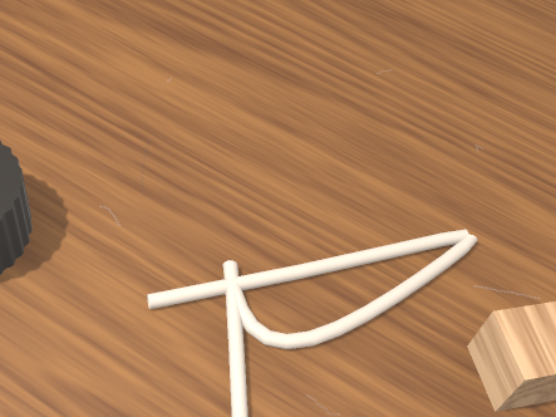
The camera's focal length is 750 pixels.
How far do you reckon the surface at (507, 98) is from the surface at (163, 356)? 0.232 metres
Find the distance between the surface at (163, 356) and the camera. 0.279 metres
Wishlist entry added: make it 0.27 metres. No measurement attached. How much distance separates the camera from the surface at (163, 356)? 0.279 metres
